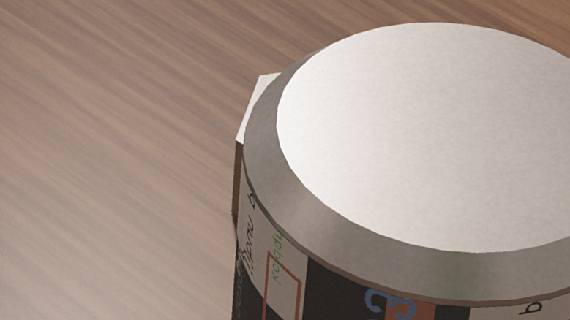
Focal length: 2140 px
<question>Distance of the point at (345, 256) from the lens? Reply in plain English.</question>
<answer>I'd estimate 254 mm.</answer>
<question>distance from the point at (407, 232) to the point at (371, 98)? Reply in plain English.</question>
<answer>It's about 25 mm.</answer>
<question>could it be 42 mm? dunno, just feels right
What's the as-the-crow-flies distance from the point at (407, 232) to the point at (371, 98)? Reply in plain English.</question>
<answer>25 mm or so.</answer>
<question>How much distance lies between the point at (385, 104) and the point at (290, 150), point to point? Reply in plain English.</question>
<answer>Somewhere around 16 mm.</answer>
